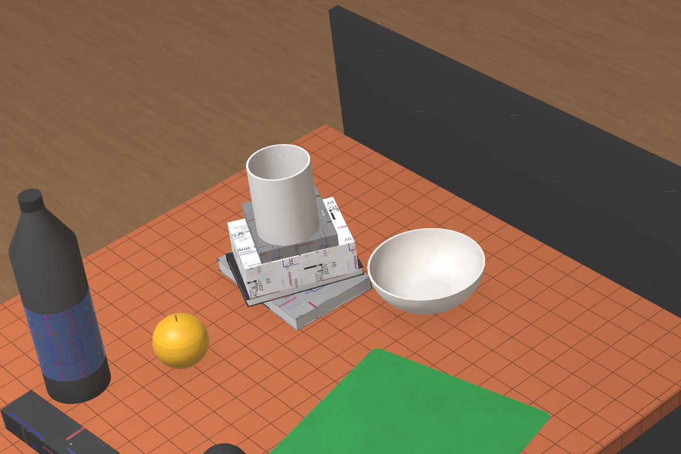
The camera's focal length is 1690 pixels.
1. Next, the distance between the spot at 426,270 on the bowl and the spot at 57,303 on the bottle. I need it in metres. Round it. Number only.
0.5
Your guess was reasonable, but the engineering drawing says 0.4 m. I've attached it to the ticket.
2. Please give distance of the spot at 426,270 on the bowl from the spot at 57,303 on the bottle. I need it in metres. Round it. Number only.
0.4
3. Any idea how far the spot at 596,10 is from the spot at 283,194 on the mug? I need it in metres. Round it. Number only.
1.9
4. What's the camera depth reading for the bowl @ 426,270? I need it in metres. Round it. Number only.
1.8
